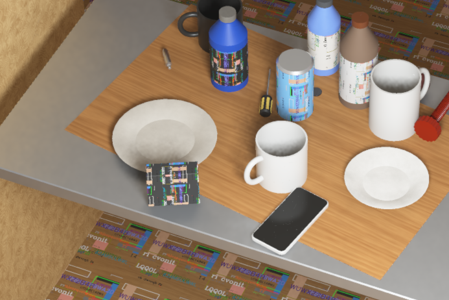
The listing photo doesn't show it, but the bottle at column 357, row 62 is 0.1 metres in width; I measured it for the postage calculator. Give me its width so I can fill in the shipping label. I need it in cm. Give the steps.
True span ~ 10.0 cm, as given
There's nothing to calculate: the width is 10.0 cm.
